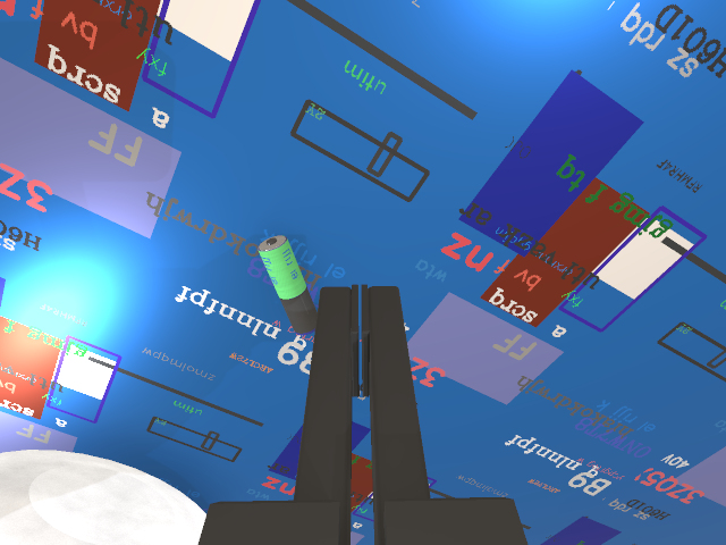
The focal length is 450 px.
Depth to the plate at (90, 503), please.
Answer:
~32.1 centimeters
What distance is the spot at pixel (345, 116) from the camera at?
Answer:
~18.1 centimeters
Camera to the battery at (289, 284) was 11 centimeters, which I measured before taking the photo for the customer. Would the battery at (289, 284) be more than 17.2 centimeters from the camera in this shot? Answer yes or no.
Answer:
no
